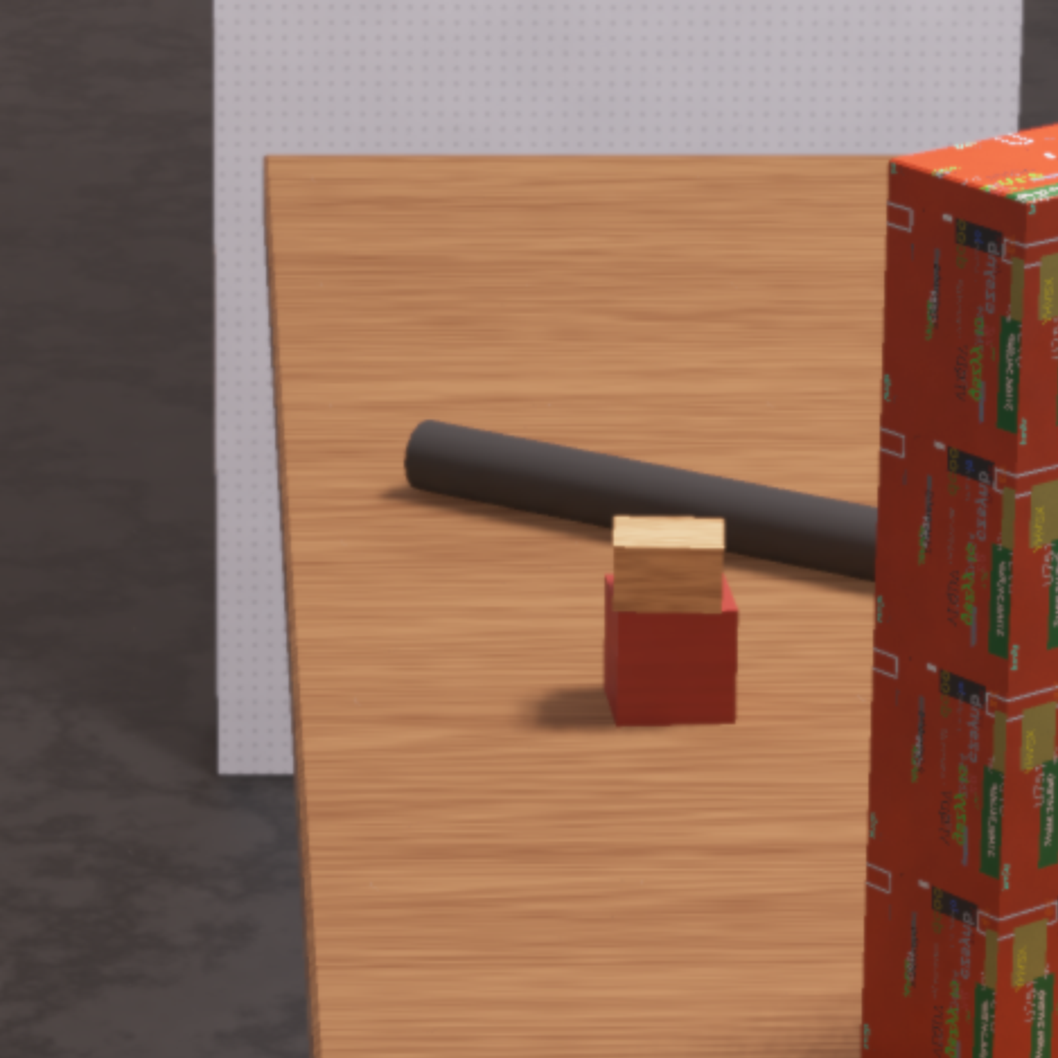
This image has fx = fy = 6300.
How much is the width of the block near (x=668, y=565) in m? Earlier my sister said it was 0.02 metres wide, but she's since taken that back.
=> Probably around 0.03 metres.
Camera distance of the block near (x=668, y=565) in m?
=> Looks like 1.95 metres.
